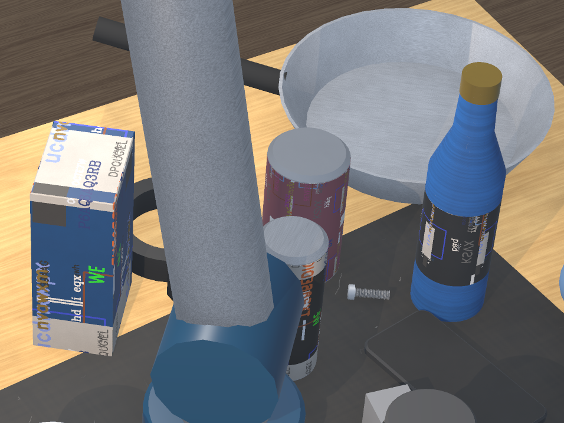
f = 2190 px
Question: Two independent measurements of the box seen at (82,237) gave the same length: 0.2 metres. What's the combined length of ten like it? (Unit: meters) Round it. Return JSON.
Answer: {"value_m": 2}

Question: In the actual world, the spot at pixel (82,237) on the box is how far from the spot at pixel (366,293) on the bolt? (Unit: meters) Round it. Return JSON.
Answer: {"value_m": 0.3}

